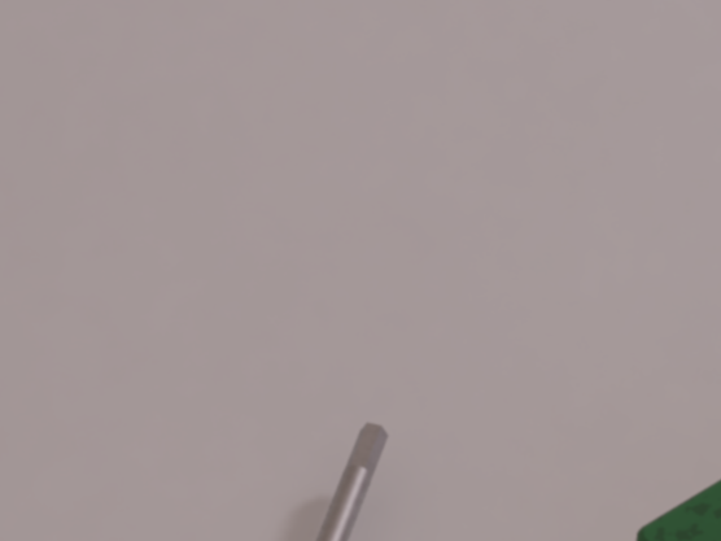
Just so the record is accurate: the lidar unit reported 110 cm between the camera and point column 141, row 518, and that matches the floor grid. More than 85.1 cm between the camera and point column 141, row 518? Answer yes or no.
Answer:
yes
